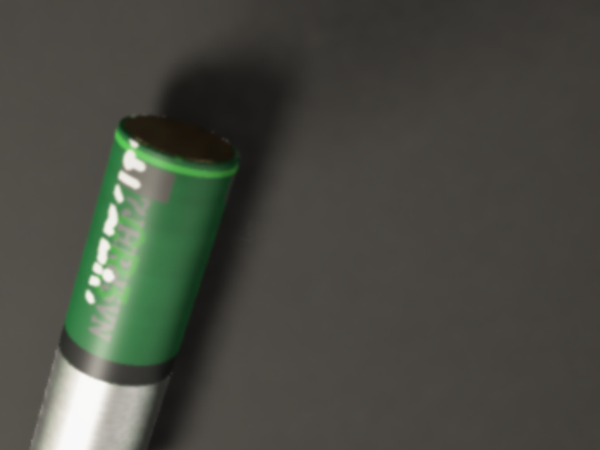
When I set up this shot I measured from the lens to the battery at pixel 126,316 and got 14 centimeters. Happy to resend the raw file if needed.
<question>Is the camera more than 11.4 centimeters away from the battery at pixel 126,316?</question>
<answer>Yep</answer>
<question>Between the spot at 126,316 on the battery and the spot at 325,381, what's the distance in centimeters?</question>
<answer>4</answer>
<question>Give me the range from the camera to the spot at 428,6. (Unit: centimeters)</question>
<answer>13.9</answer>
